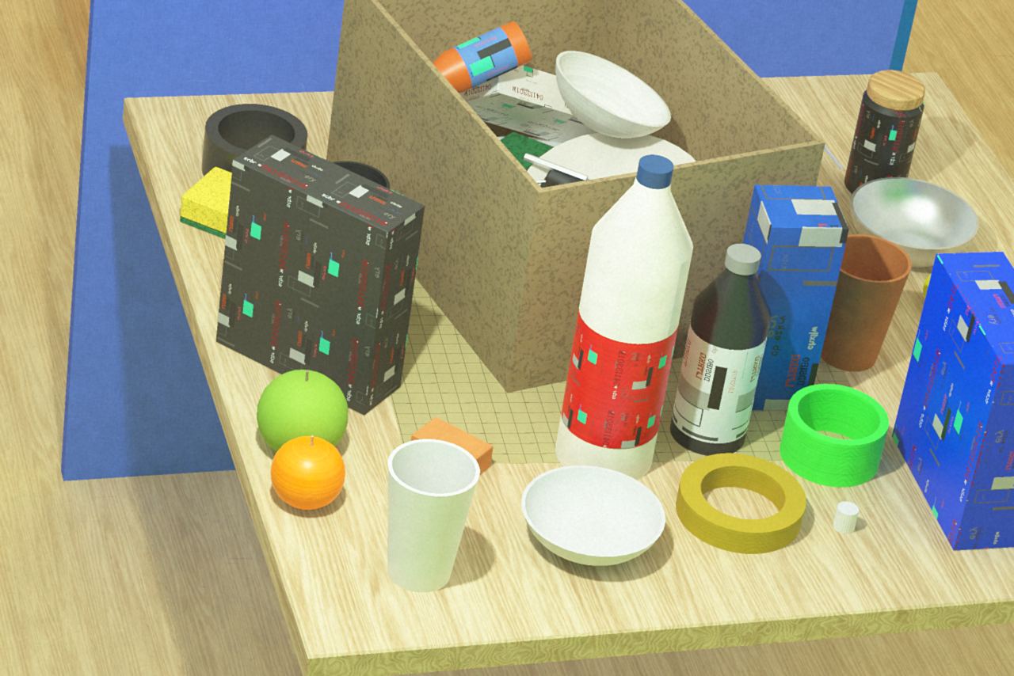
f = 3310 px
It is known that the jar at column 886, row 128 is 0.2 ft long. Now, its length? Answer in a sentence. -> It's 0.2 ft.
